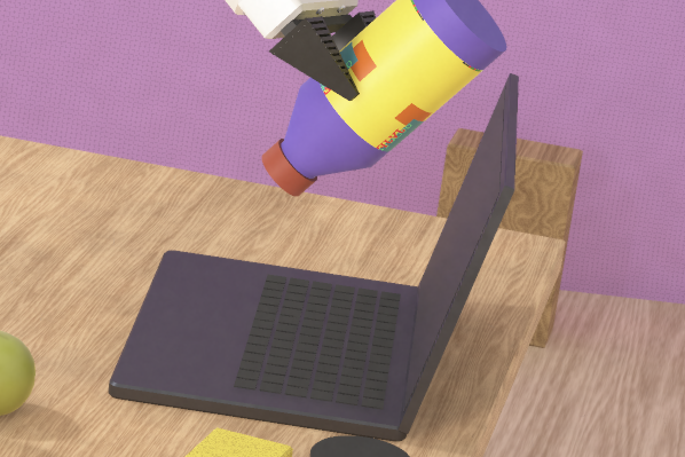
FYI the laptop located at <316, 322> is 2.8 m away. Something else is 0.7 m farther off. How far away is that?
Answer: That comes to 3.5 m.
